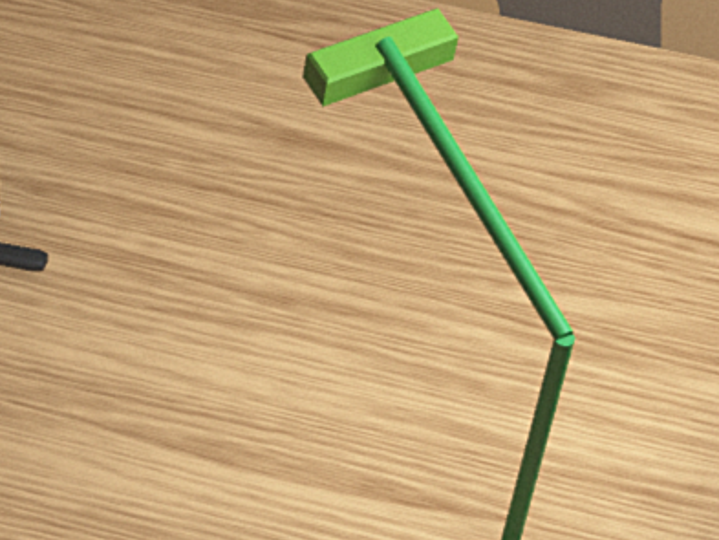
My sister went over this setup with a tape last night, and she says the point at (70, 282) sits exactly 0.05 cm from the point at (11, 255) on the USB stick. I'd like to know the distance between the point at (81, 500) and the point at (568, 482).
0.32 meters or so.

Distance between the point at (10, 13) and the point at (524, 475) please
roughly 0.76 meters

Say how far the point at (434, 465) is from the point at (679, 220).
approx 0.3 meters

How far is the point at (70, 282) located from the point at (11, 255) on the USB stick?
Roughly 0.05 meters. The 0.05 cm figure must have the wrong number or unit.

